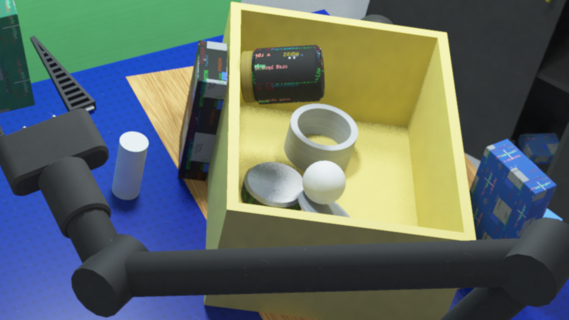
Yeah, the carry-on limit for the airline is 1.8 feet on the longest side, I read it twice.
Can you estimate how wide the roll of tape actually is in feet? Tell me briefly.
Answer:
I'd say 0.3 feet.
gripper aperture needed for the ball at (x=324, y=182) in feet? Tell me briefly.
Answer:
It's about 0.2 feet across.
